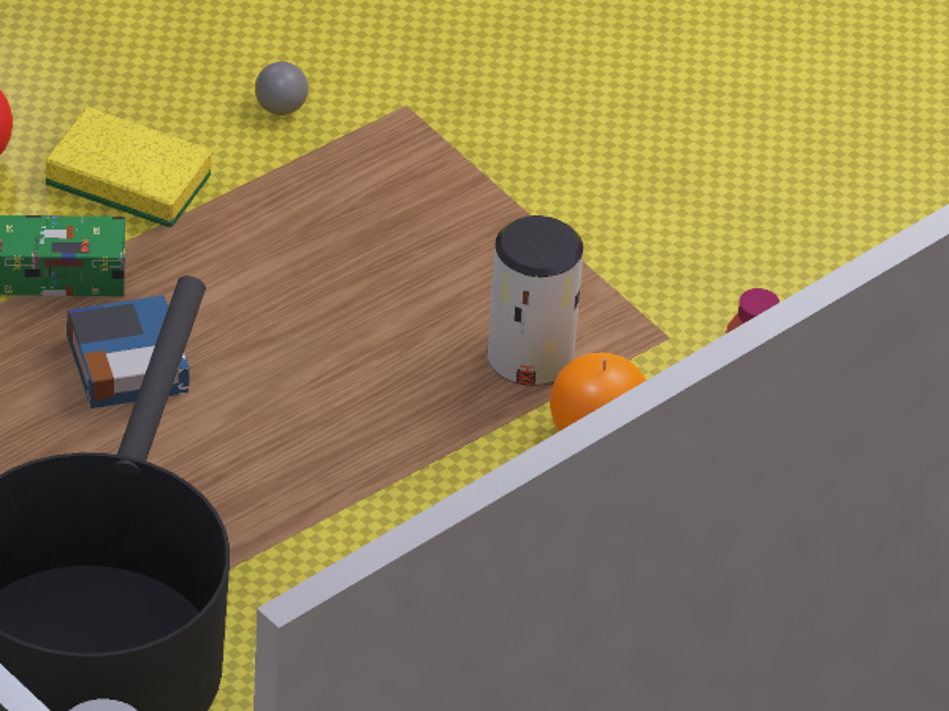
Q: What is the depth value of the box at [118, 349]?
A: 4.34 metres
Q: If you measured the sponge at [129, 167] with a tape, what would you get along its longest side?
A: 0.12 metres
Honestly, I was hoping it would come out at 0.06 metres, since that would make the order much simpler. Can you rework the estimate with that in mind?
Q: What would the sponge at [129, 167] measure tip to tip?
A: 0.12 metres
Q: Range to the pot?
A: 4.21 metres
